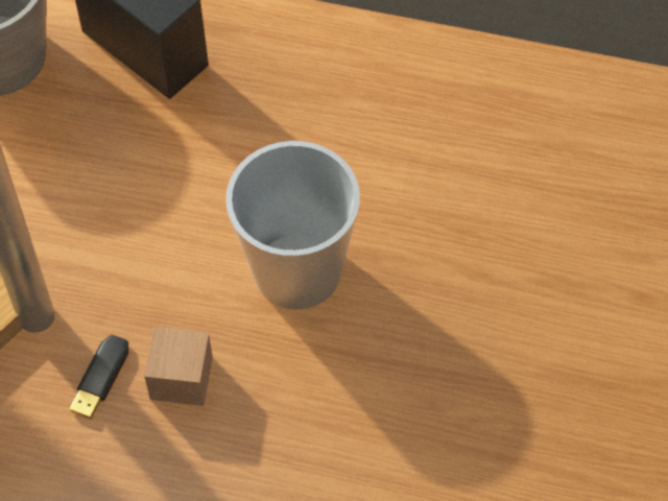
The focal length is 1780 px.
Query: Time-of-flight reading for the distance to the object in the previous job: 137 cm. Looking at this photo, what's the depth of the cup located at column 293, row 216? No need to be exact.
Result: 98 cm
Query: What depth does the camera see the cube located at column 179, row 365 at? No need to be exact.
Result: 92 cm
